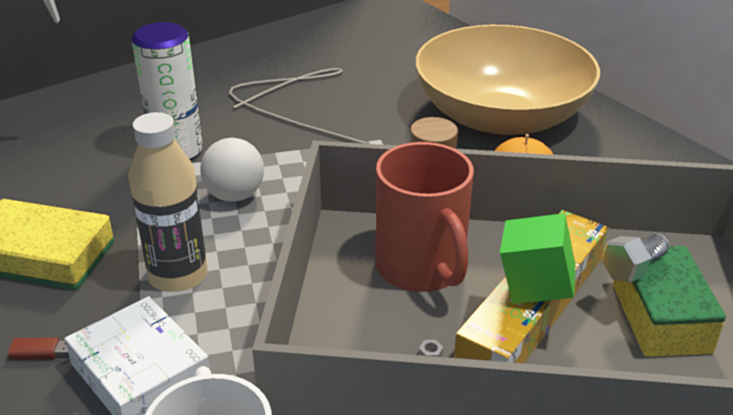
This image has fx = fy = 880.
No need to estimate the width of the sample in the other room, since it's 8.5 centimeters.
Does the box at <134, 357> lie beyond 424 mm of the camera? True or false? true
